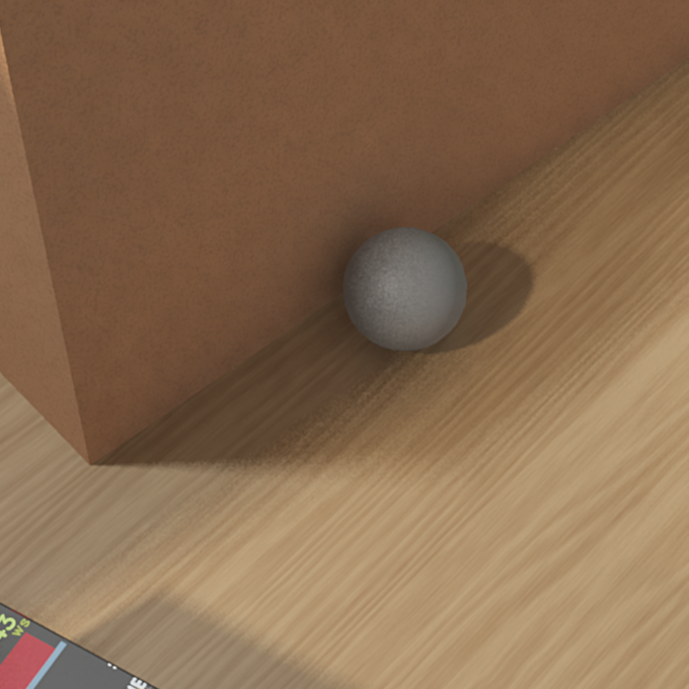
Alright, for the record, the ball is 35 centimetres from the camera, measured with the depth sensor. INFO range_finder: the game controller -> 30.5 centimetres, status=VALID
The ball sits 35 centimetres from the camera.
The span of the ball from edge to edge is 2.9 centimetres.
